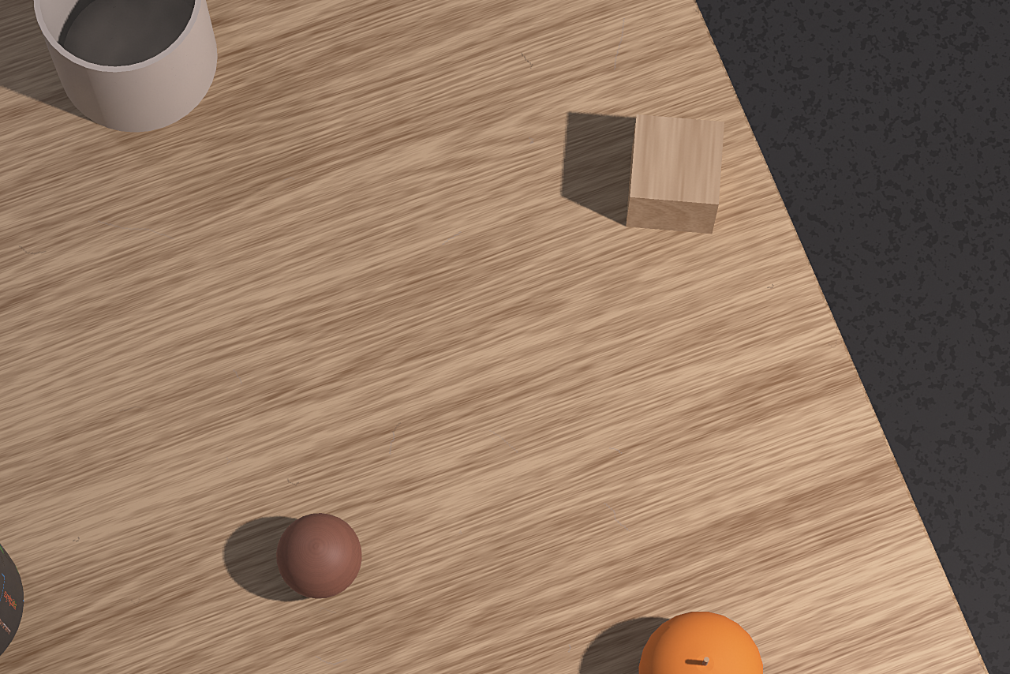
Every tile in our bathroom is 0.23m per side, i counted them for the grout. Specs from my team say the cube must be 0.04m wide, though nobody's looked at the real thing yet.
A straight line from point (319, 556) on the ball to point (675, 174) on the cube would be 0.27m long.
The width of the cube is 0.05m.
